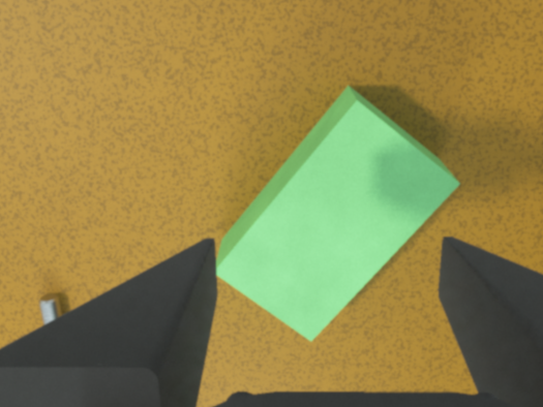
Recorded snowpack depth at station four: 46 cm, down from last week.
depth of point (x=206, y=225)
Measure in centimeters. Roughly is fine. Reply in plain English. I'd say 31 cm.
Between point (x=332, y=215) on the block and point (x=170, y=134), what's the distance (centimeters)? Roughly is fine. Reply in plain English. They're about 9 cm apart.
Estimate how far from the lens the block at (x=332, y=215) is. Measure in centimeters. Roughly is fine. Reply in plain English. 26 cm or so.
